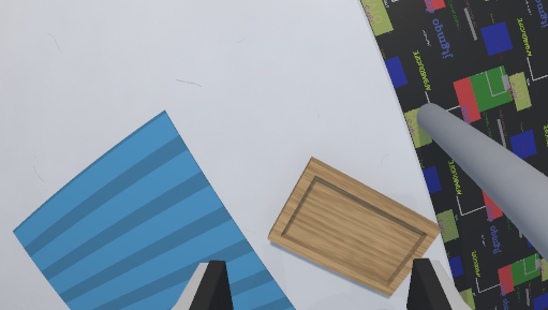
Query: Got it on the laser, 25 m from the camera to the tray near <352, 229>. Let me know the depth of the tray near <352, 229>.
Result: Roughly 25.3 centimeters. The 25 m figure must have the wrong number or unit.
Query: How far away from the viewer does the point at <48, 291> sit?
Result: 32.5 centimeters.
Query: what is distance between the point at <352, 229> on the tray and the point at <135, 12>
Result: 21.3 centimeters.
